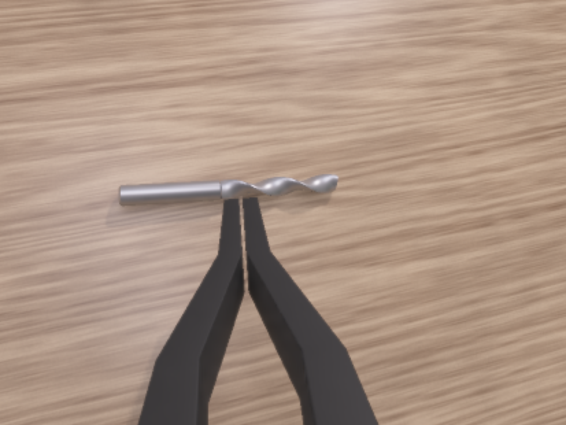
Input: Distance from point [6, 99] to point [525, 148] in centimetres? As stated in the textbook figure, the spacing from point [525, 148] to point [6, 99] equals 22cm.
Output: 22
